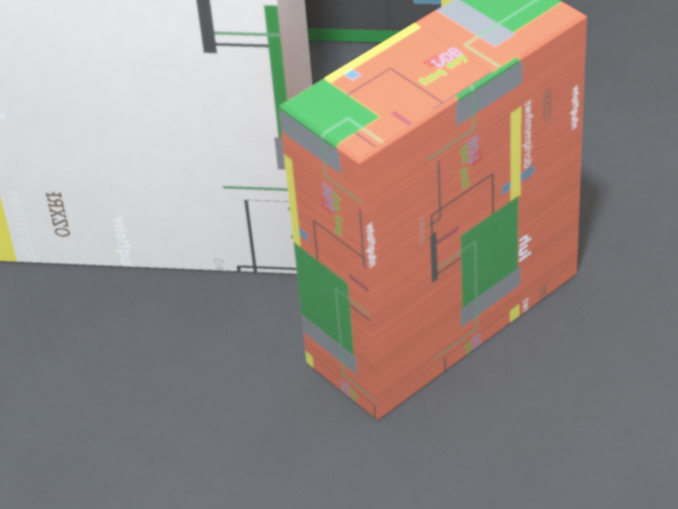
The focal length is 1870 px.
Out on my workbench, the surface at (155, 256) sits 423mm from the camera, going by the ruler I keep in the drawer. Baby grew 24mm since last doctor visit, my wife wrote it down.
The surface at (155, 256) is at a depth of 423mm.
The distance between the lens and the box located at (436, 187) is 360mm.
